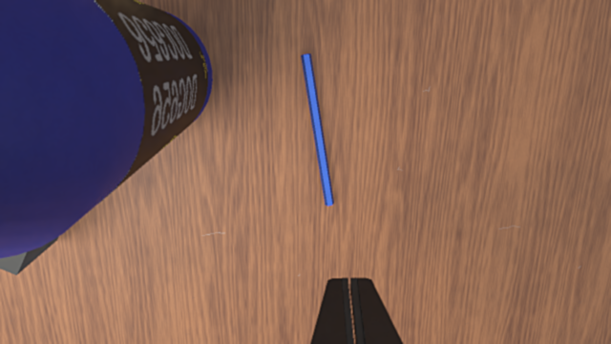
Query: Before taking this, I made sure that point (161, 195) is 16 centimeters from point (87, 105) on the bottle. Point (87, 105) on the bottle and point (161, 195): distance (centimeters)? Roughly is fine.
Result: 16 centimeters
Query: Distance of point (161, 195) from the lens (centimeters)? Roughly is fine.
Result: 23 centimeters
